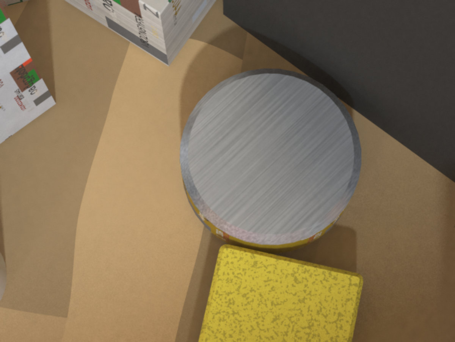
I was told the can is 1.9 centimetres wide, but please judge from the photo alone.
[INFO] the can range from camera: 45.7 centimetres
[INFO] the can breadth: 8.4 centimetres
